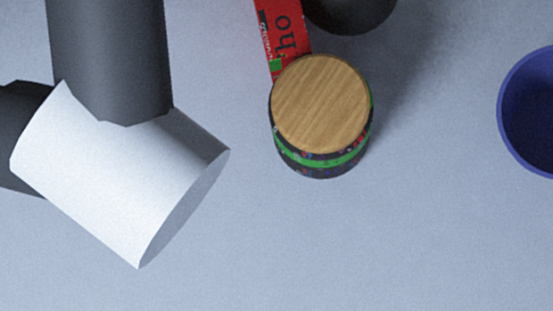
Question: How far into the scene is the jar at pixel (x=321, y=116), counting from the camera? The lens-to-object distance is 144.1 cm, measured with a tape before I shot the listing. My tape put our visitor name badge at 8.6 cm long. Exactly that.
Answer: 144.1 cm

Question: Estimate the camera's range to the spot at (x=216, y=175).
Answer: 121 cm

